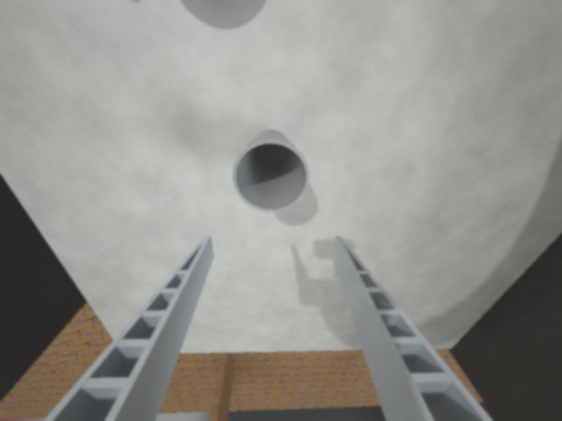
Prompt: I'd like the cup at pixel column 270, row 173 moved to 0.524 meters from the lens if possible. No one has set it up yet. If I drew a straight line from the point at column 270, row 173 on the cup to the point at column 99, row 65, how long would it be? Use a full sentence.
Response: In the real scene, the point at column 270, row 173 on the cup and the point at column 99, row 65 are separated by 0.217 meters, point to point.

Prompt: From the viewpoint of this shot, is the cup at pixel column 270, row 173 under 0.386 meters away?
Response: yes

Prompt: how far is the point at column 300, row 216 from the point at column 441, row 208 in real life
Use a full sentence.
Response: Taking depth into account, the point at column 441, row 208 and the point at column 300, row 216 are 0.234 meters apart.

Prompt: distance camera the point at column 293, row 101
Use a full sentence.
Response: The camera is separated from the point at column 293, row 101 by 0.245 meters.

